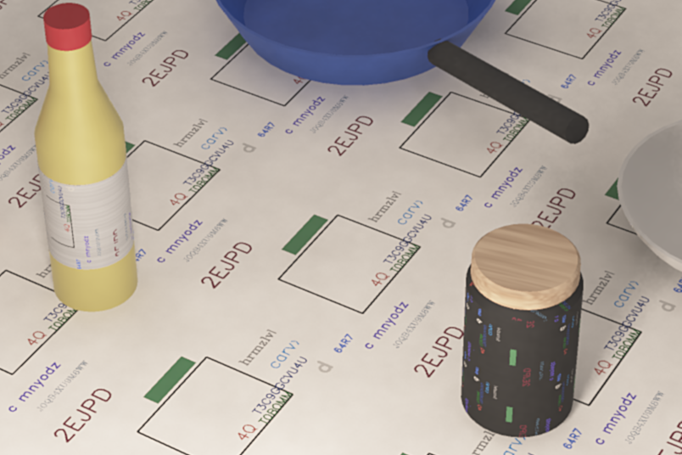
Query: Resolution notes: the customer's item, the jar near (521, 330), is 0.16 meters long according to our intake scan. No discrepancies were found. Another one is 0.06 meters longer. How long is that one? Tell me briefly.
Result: That would be 0.22 meters.
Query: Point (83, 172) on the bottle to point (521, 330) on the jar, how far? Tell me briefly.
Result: Straight line: 0.35 meters.
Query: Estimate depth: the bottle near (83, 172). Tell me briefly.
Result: The depth is 1.58 meters.
